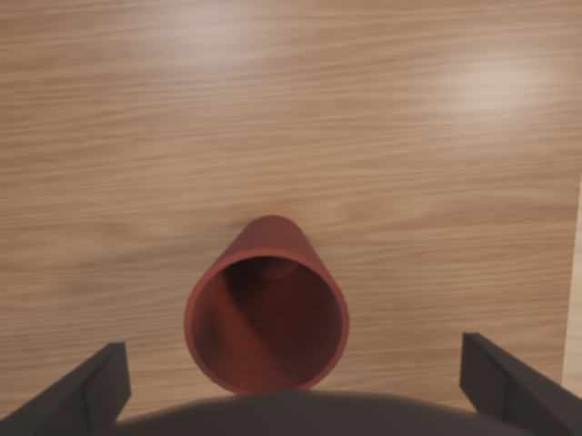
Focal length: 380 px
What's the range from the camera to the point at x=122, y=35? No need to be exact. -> 23 cm
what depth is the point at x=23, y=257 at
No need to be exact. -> 26 cm
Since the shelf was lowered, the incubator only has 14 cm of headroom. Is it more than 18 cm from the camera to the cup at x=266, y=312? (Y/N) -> Y
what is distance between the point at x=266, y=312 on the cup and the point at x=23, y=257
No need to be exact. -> 17 cm
